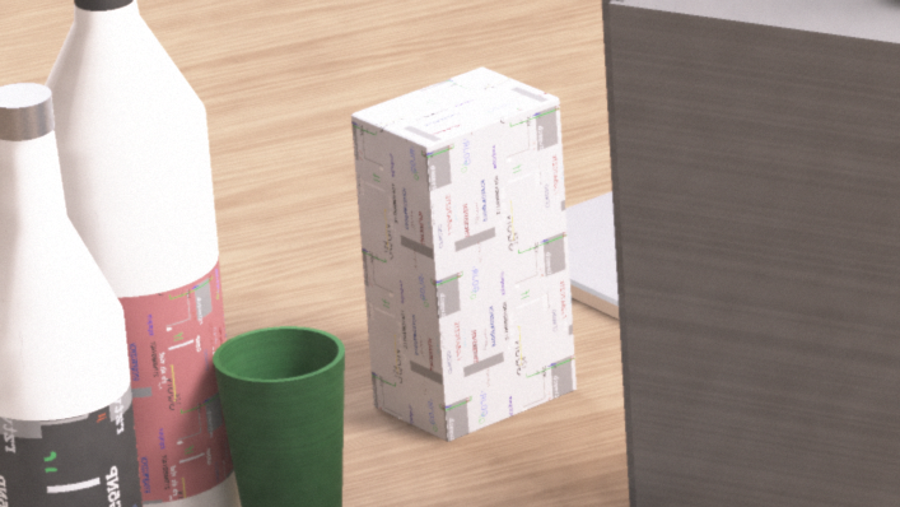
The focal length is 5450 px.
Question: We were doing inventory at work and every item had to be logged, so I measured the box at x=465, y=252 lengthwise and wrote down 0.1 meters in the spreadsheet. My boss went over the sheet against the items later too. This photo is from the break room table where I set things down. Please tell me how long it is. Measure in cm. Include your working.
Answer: Real size = 10.0 cm, as given
Answer: 10.0 cm
